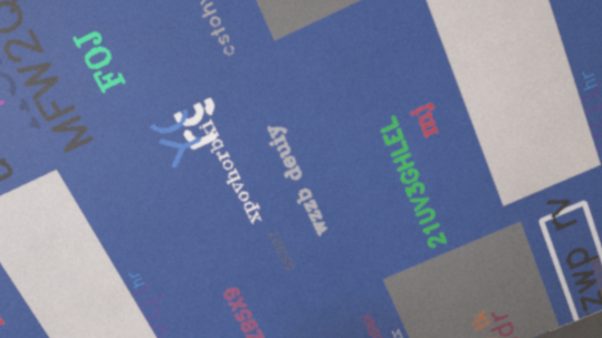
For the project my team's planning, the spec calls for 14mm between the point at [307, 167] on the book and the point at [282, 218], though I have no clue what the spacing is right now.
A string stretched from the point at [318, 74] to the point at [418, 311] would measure 78mm.
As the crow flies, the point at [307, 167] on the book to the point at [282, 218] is 17mm.
